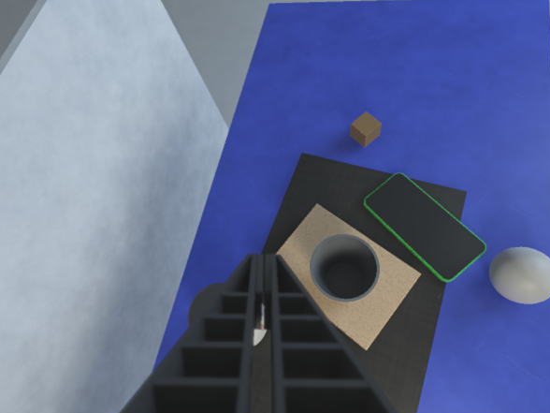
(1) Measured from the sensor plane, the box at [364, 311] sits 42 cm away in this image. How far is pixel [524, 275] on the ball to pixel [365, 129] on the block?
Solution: From pixel [524, 275] on the ball to pixel [365, 129] on the block it is 27.7 cm.
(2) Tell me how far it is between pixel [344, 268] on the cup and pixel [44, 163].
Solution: Measured point to point, pixel [344, 268] on the cup and pixel [44, 163] are 51.8 cm apart.
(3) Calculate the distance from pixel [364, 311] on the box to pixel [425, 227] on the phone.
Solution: Taking depth into account, pixel [364, 311] on the box and pixel [425, 227] on the phone are 14.6 cm apart.
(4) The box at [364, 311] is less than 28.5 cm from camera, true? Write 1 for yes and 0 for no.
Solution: 0
